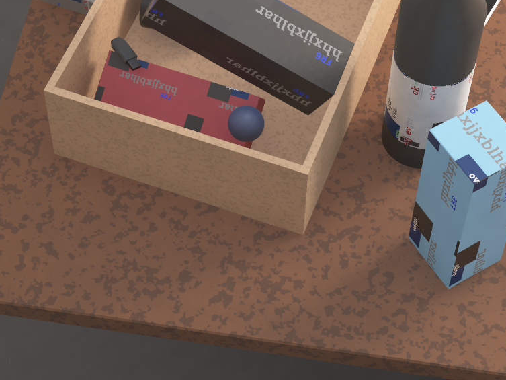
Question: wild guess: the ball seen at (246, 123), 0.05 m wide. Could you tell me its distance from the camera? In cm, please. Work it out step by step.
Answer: Physical size: about 3.9 cm
Edges: (228, 123), (264, 123)
Apparent size = 264 - 228 = 36 px
Focal length: about 1470 px
Depth = focal length * physical size / apparent size = 1470 * 3.9 / 36 = 159.2 cm
